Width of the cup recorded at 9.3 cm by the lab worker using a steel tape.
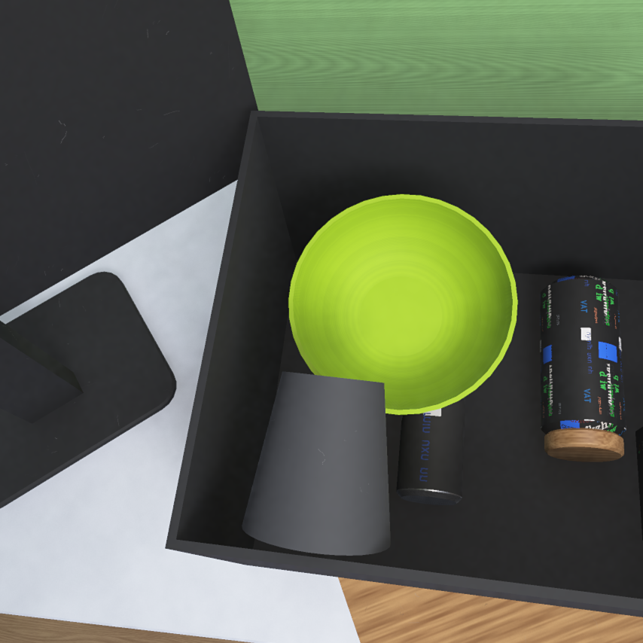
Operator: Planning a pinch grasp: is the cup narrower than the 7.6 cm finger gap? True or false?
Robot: False
